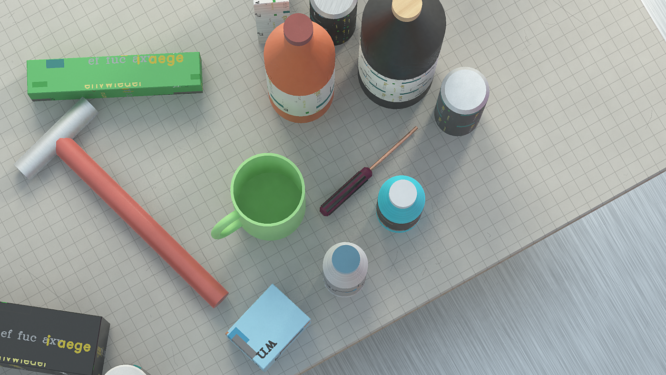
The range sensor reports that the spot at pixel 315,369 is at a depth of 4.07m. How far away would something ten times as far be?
40.7m

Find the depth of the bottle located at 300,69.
2.86m

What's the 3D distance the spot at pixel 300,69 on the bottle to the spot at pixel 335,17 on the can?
0.17m

